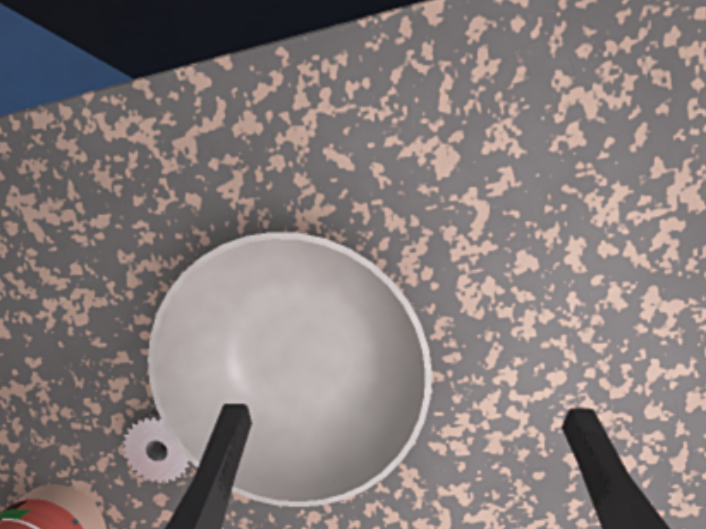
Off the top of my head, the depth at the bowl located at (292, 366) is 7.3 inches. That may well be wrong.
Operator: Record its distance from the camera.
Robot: 9.2 inches
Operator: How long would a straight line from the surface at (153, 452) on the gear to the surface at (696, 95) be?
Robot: 13.8 inches
